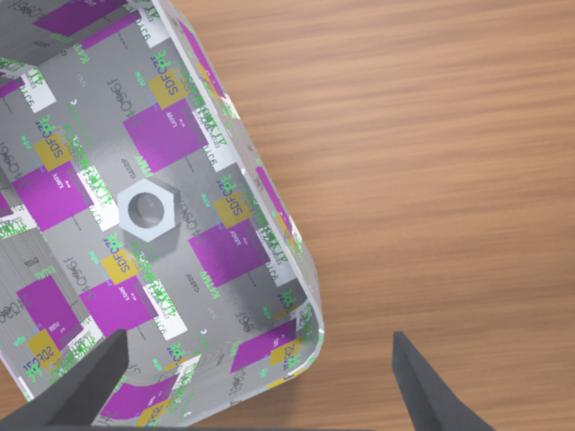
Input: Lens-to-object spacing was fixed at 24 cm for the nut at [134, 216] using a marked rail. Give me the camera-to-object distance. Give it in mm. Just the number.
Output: 240
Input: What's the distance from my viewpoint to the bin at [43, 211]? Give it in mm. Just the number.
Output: 250
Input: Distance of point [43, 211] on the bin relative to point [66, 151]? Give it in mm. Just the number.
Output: 35
